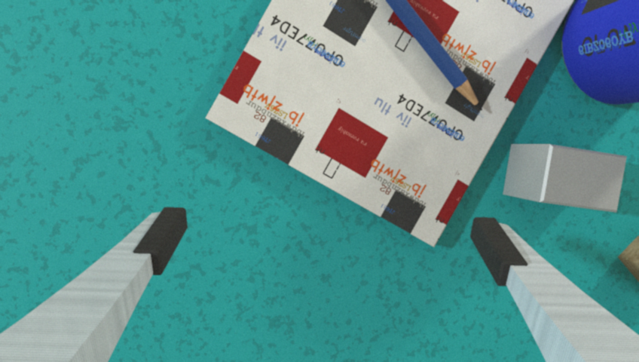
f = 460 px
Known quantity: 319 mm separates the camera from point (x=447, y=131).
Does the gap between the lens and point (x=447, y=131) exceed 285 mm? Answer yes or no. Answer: Yes.
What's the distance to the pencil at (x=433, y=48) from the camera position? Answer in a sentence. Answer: The pencil at (x=433, y=48) sits 302 mm from the camera.
